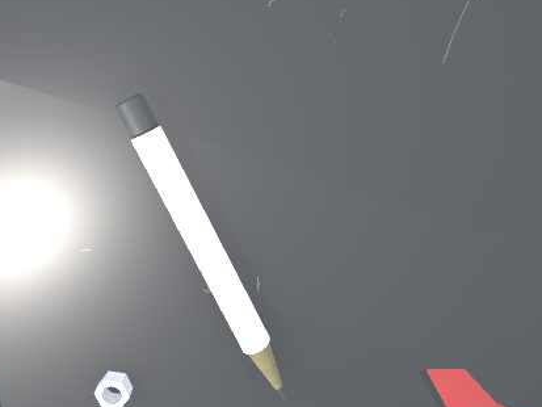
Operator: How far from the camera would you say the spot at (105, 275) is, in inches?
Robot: That's 7.6 inches.
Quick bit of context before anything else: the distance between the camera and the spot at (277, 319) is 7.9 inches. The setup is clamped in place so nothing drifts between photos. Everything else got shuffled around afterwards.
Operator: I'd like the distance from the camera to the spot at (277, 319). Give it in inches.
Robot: The camera is 7.9 inches from the spot at (277, 319).
